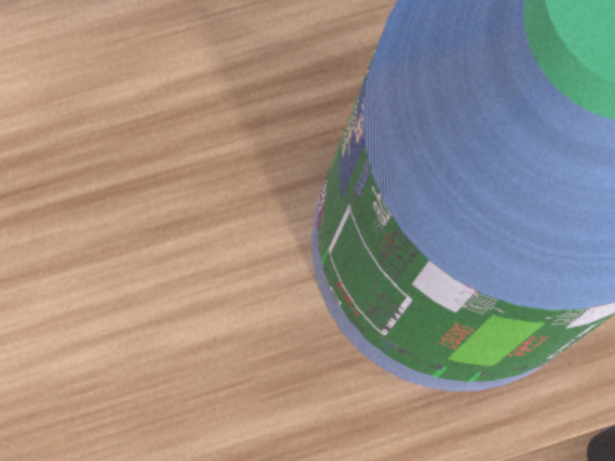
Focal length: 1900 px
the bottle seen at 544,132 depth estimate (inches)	10.5
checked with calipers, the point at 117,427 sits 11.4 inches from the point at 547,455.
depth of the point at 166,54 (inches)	16.1
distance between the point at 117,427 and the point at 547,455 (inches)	11.4
